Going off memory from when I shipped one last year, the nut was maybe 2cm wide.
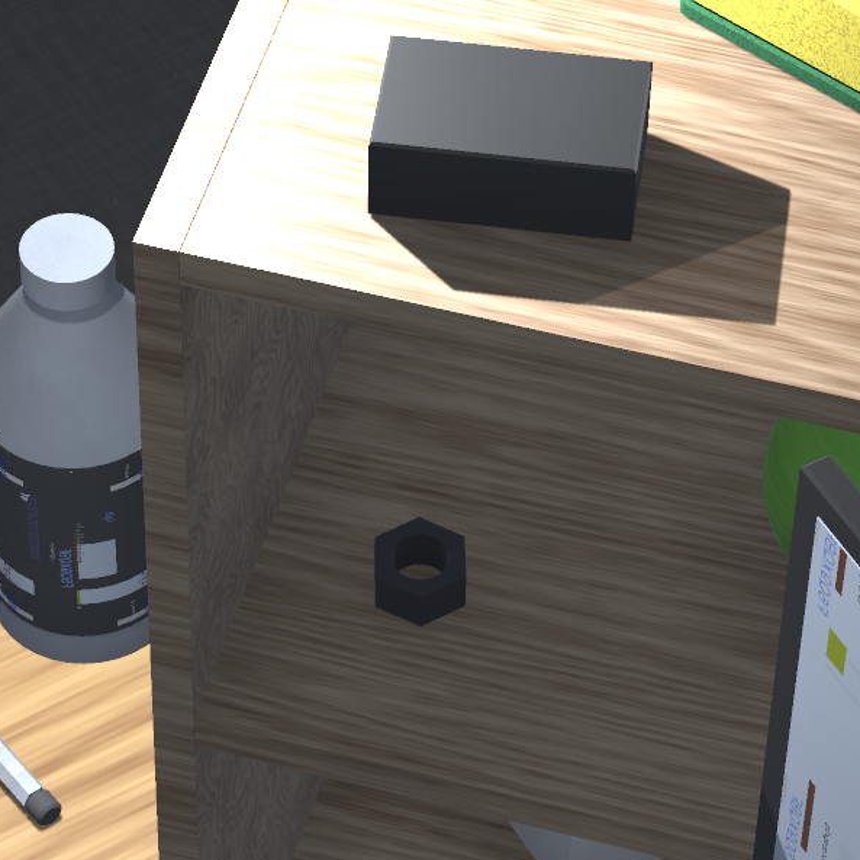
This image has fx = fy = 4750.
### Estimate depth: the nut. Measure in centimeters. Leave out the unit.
136

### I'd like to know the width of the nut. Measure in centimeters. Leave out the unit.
2.5

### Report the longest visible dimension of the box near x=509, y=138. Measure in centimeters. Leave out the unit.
6.7

